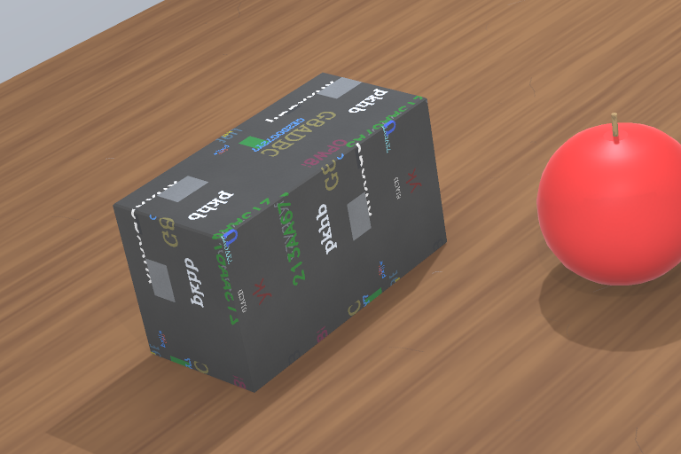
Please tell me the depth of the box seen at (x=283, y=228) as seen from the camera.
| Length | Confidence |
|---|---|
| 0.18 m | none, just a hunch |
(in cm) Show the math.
Actual size ≈ 15.0 cm
Edge pixels: (144, 323), (432, 141)
Size in the image = √((432 - 144)² + (323 - 141)²) = 341 px
Focal length ≈ 1760 px
Depth = focal length · actual size / size in the image = 1760 · 15.0 / 341 = 77.4 cm
